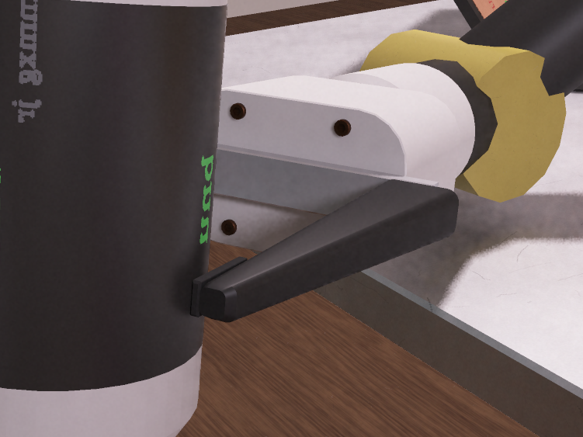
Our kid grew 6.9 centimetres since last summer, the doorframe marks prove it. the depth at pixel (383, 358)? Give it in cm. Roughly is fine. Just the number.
179
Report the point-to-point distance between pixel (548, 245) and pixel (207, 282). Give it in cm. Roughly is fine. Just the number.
28
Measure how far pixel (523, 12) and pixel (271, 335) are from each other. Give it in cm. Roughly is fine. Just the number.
147
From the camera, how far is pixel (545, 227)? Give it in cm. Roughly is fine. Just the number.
46
